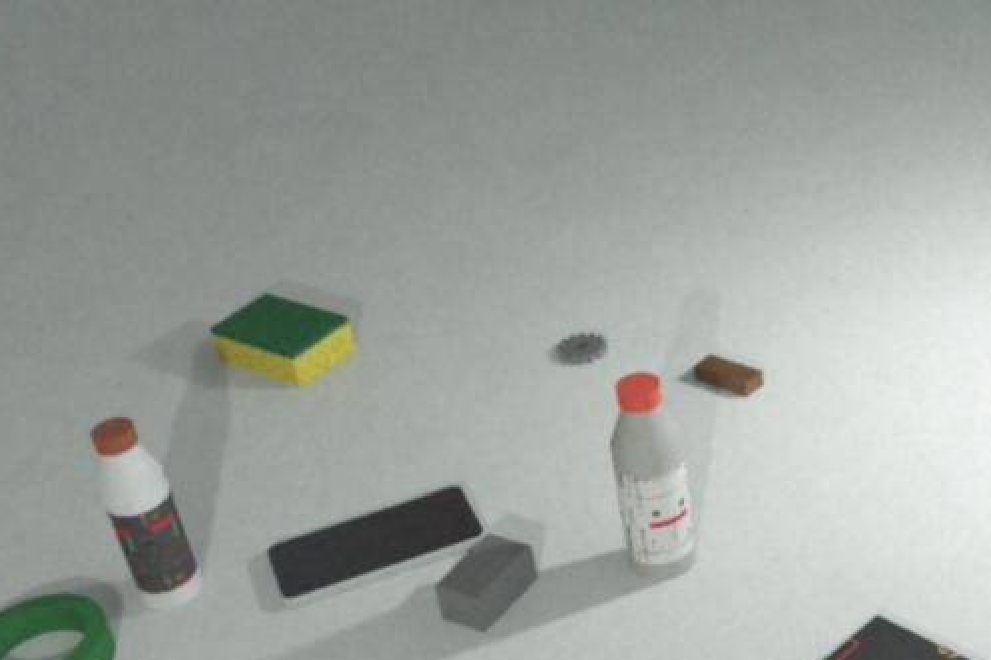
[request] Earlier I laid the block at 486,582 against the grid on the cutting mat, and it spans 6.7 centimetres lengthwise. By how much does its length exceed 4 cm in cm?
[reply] 2.7 cm
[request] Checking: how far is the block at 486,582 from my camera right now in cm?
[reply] 95.3 cm
